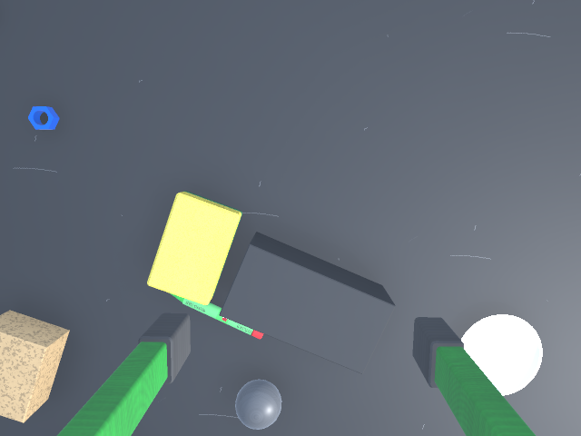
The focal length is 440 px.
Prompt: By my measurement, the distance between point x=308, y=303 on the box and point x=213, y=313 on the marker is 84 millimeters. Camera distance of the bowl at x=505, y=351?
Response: 344 millimeters

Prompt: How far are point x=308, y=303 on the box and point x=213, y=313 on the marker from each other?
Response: 84 millimeters

